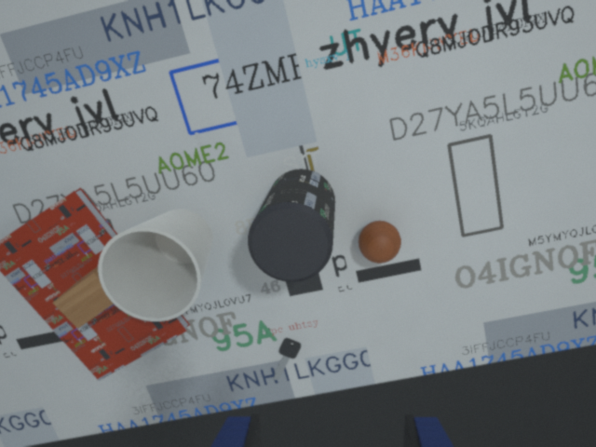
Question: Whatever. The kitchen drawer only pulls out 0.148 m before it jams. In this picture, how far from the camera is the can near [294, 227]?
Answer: The can near [294, 227] sits about 0.373 m away.

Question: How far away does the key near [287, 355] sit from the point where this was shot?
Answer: The key near [287, 355] sits about 0.549 m away.

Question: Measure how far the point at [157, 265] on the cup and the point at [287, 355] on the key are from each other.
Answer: Around 0.17 m.

